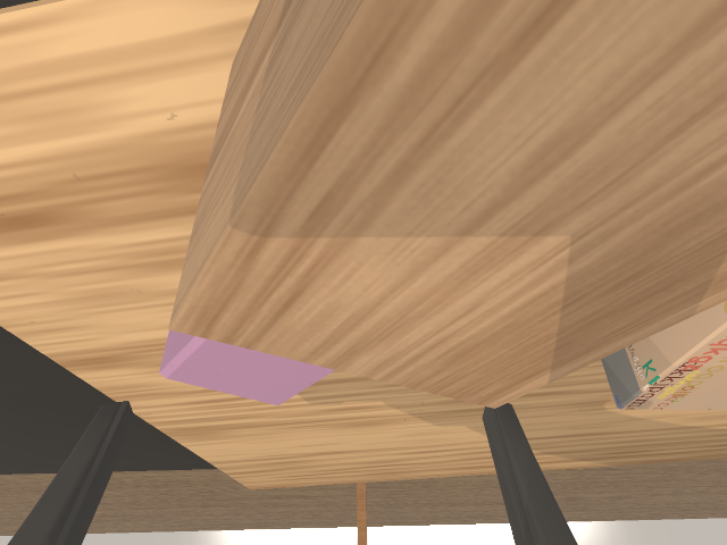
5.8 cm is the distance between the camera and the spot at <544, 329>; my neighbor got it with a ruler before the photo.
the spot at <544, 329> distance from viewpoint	5.8 cm.
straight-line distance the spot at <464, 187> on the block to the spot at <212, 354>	7.1 cm.
